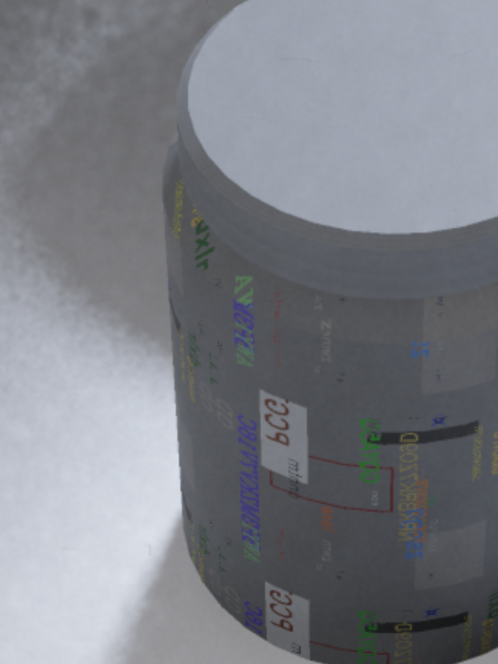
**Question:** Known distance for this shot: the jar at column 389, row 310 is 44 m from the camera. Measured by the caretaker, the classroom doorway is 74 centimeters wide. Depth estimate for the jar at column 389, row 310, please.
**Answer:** Roughly 44.4 centimeters. The 44 m figure must have the wrong number or unit.

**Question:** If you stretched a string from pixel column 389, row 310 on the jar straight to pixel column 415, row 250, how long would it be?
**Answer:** 1.5 centimeters

